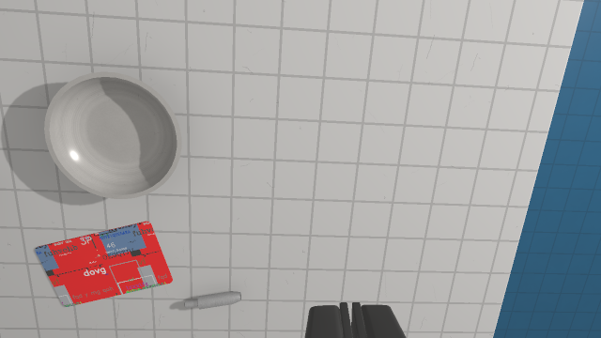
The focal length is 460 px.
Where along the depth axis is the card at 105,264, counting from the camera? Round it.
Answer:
roughly 34 cm
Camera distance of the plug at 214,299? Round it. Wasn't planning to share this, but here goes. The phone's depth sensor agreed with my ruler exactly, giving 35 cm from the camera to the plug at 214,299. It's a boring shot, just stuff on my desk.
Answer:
35 cm
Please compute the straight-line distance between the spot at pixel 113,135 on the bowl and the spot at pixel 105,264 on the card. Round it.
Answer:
roughly 10 cm
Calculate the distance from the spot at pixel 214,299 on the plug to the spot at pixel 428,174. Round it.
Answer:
roughly 19 cm
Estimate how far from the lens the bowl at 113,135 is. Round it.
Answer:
roughly 30 cm
